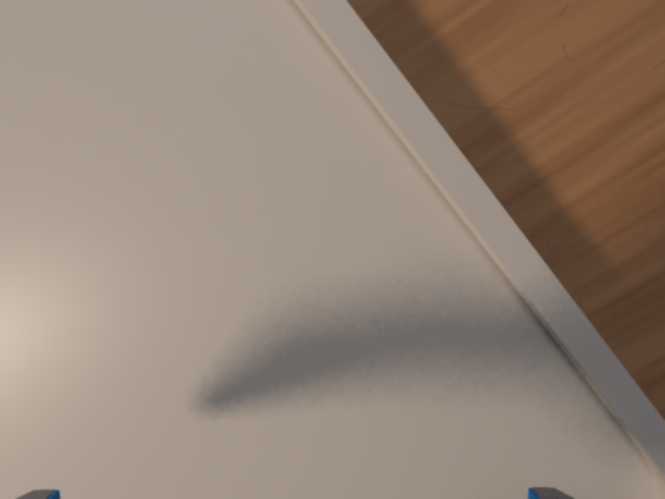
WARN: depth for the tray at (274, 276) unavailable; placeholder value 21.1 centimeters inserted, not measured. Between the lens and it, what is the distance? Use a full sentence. The camera is separated from the tray at (274, 276) by 11.9 centimeters.
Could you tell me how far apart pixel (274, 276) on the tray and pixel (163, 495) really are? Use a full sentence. In the real scene, pixel (274, 276) on the tray and pixel (163, 495) are separated by 7.6 centimeters, point to point.
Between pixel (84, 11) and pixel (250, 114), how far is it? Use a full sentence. The direct distance between pixel (250, 114) and pixel (84, 11) works out to 4.8 centimeters.
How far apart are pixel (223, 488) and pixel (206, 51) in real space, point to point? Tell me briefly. As the crow flies, pixel (223, 488) to pixel (206, 51) is 12.1 centimeters.
